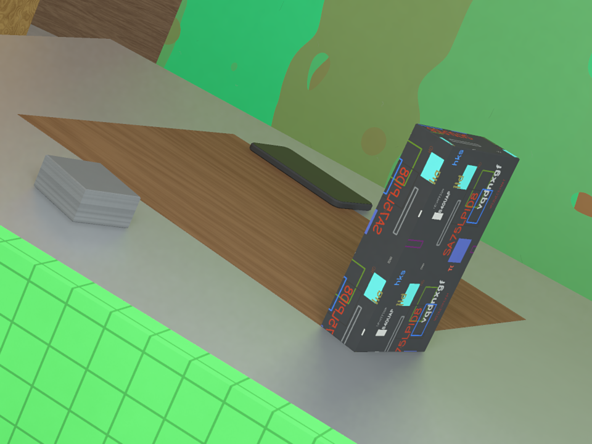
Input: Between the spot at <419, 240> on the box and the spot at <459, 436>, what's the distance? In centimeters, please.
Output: 15.9cm
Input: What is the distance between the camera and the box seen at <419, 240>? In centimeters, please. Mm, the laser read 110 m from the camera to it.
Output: It looks closer to 114.4cm, so I'd double-check that 110 m.
